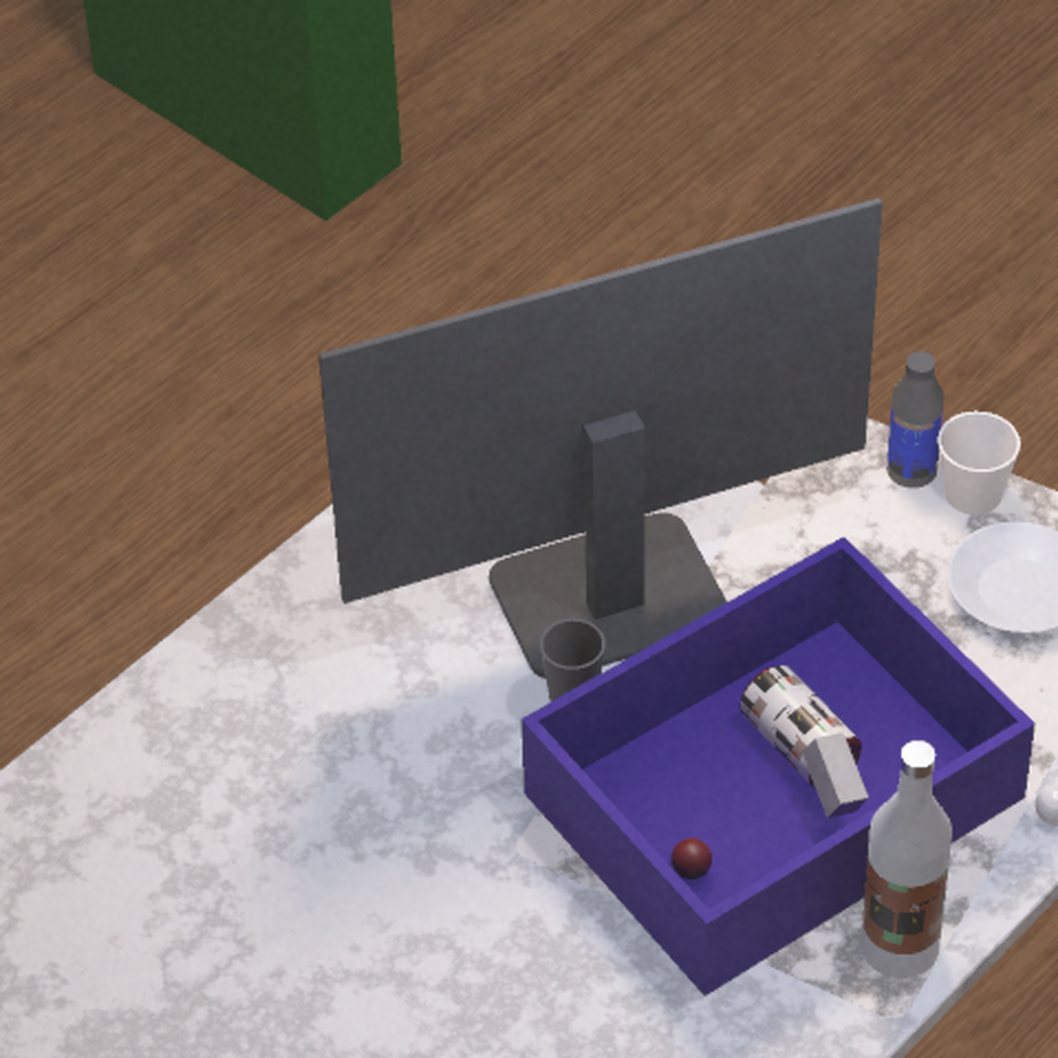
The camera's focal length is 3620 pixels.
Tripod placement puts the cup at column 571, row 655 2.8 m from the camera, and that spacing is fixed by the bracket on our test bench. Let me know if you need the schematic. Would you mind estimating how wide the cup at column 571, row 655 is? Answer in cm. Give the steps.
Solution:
Distance = 280.0 cm (your figure)
Edge pixels: (543, 662), (603, 651)
Apparent size = sqrt((603 - 543)^2 + (662 - 651)^2) = 61 px
Actual size = distance * apparent size / focal length = 280.0 * 61 / 3620 = 4.7 cm
